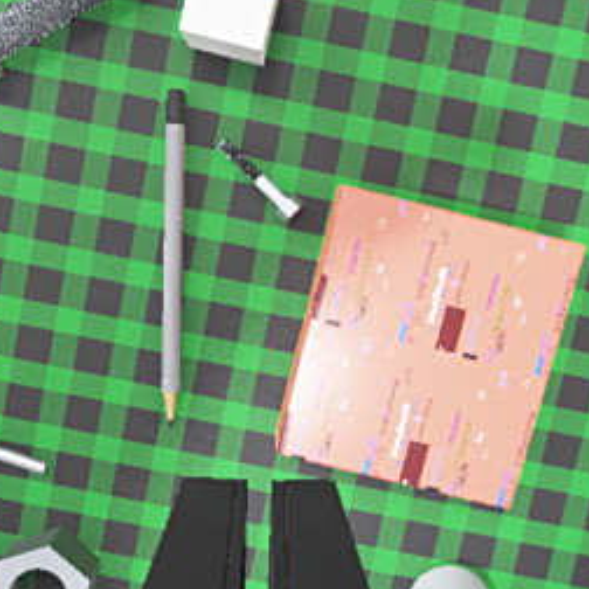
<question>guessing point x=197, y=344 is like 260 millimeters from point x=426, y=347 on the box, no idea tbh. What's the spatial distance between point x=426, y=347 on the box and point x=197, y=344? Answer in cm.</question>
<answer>9.7 centimetres</answer>
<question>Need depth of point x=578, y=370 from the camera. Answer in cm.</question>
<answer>32.6 centimetres</answer>
